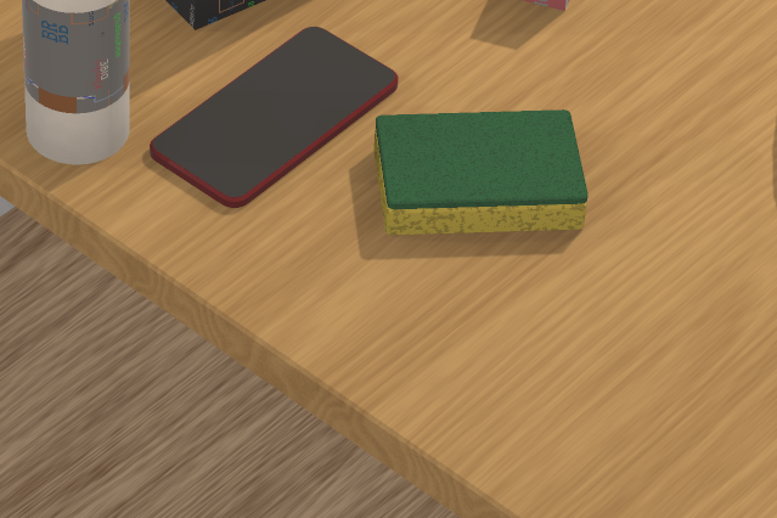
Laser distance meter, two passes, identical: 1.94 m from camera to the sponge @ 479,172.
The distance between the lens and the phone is 2.01 m.
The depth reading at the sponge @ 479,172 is 1.94 m.
